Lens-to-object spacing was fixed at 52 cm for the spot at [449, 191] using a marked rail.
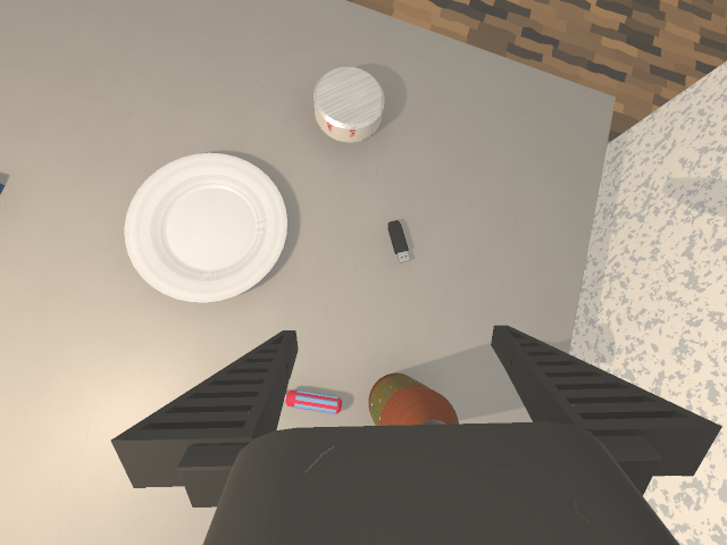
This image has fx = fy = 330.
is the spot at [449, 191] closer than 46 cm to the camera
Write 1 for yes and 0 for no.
0
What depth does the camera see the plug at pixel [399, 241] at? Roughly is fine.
About 48 cm.
